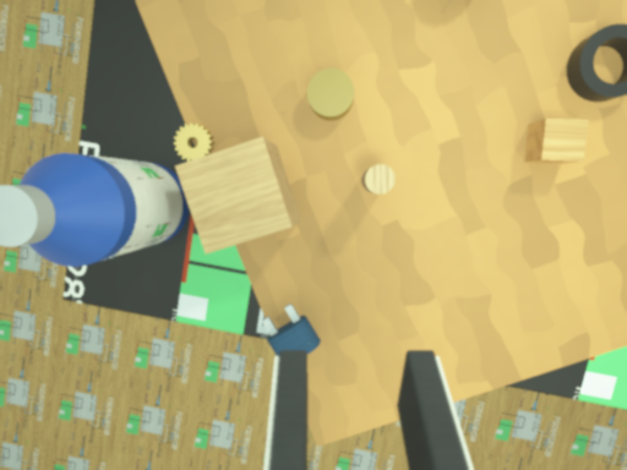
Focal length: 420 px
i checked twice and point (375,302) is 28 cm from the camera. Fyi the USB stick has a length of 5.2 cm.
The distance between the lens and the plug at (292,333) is 26.6 cm.
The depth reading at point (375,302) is 28 cm.
